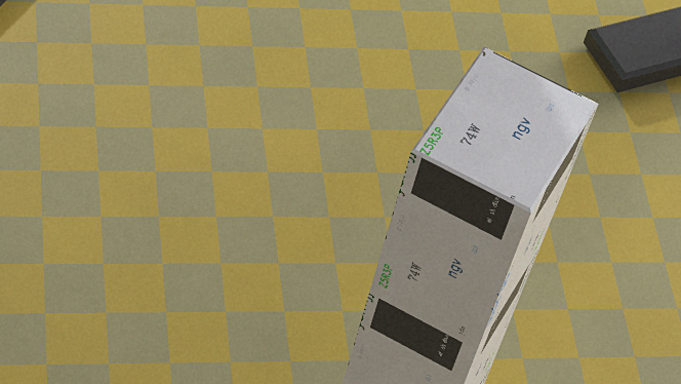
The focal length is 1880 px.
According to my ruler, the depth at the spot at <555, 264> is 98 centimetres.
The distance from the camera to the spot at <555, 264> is 98 centimetres.
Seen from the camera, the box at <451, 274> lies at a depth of 74 centimetres.
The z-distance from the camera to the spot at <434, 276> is 74 centimetres.
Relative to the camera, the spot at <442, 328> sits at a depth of 76 centimetres.
